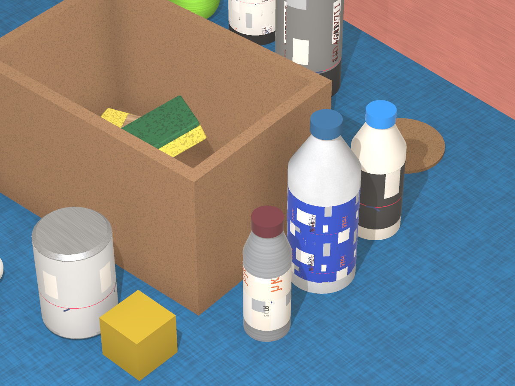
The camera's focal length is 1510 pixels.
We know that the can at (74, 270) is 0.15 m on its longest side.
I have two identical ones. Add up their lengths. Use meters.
0.3
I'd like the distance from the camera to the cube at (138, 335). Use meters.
1.63
